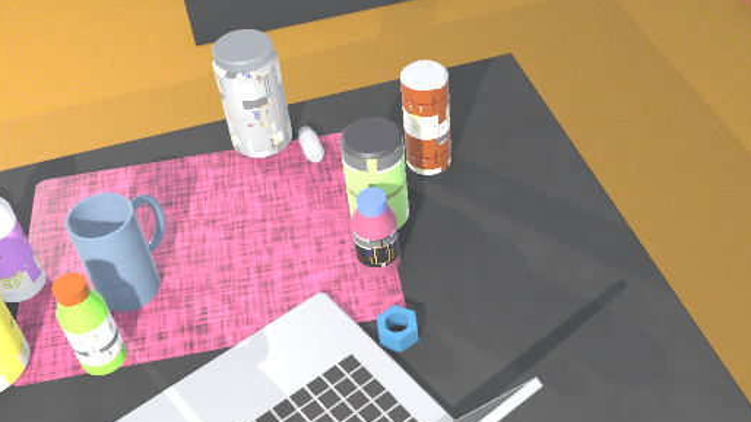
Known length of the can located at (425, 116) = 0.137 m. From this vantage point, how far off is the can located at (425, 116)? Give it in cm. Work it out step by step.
True span = 13.7 cm (from the question)
Edges: (423, 60), (428, 174)
Span in pixels = sqrt((428 - 423)**2 + (174 - 60)**2) = 114 px
Focal length ~ 920 px
Depth = focal length * true span / span in pixels = 920 * 13.7 / 114 = 110.6 cm
